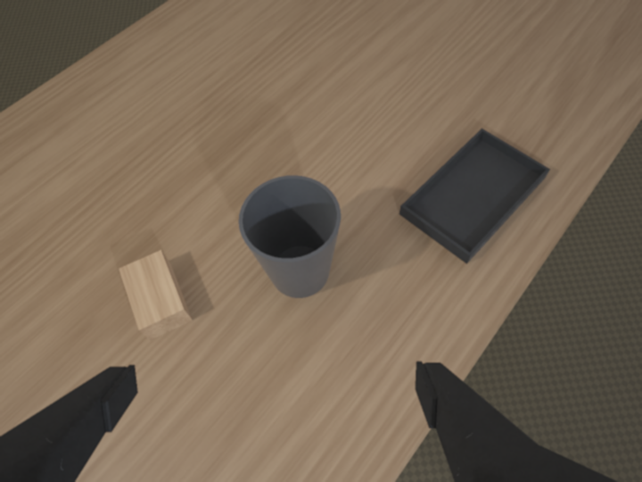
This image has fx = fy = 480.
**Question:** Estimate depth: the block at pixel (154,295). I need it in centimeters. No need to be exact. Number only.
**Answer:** 40

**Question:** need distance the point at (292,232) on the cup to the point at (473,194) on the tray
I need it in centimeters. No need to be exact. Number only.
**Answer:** 18

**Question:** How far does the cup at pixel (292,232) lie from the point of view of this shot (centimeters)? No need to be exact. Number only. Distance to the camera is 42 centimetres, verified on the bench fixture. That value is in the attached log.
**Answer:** 42

